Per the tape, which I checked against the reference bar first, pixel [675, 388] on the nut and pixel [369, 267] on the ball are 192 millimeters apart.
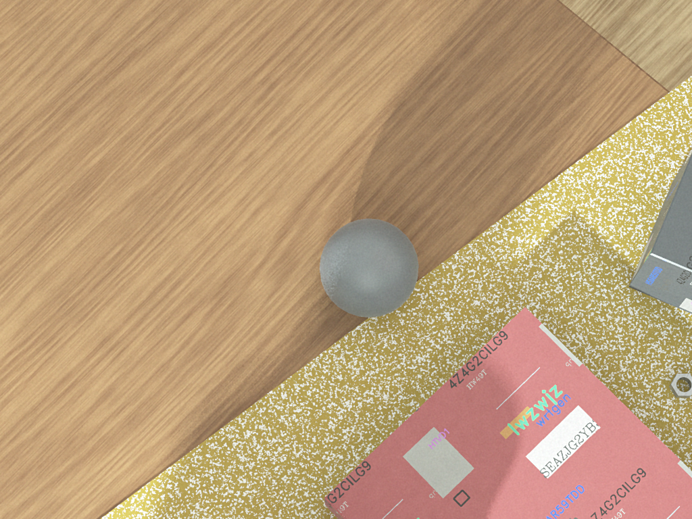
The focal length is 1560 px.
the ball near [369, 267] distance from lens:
866 millimeters
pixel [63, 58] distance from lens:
964 millimeters
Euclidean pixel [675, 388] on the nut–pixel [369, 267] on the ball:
192 millimeters
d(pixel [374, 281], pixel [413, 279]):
28 millimeters
